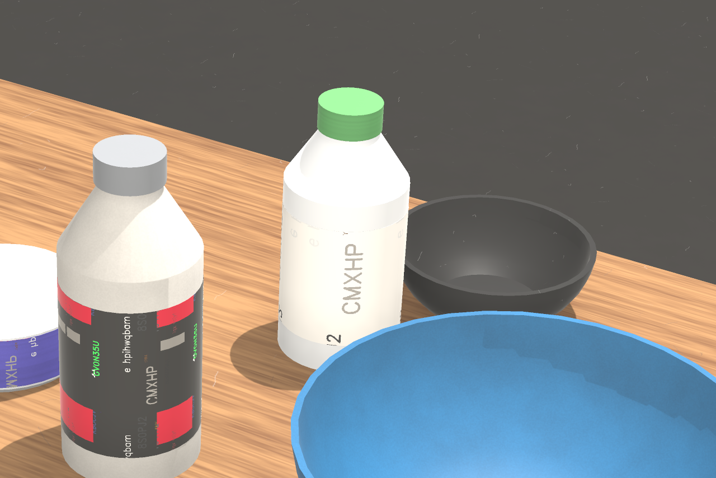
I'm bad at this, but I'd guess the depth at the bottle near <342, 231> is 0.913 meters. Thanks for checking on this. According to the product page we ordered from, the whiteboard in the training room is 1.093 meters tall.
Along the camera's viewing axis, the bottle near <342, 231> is 0.893 meters out.
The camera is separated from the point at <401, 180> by 0.904 meters.
